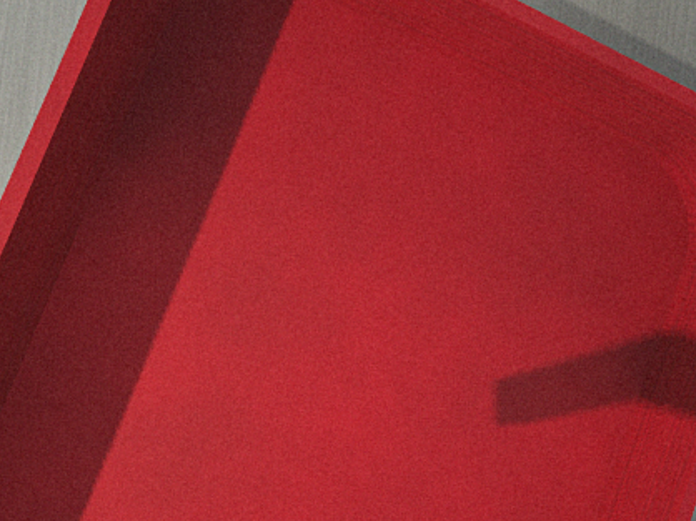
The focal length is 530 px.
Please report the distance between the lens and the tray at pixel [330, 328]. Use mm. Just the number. 184
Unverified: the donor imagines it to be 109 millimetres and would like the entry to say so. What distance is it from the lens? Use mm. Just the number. 184
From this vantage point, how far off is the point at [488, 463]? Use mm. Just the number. 185
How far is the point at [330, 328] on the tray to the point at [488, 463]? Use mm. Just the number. 76
